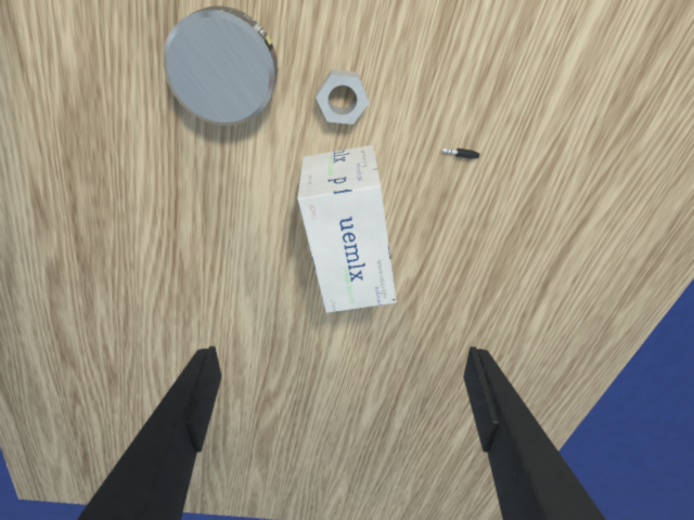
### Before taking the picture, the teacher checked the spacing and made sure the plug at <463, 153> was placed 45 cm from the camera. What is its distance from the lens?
45 cm

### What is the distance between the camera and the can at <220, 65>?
37.3 cm

